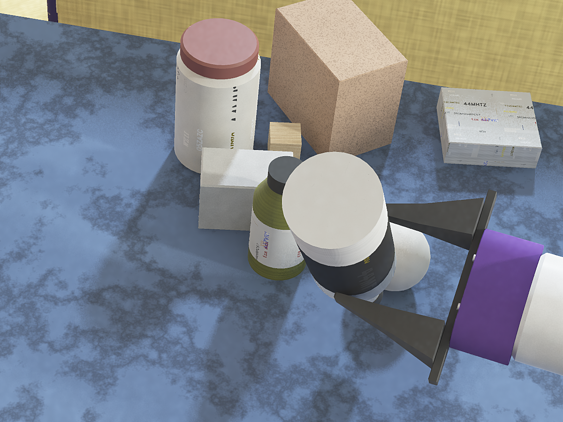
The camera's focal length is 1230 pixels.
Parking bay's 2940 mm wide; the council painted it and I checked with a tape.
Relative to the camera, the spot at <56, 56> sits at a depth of 1152 mm.
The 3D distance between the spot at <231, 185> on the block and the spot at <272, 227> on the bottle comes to 61 mm.
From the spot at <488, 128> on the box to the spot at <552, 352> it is 366 mm.
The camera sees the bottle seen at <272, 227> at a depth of 942 mm.
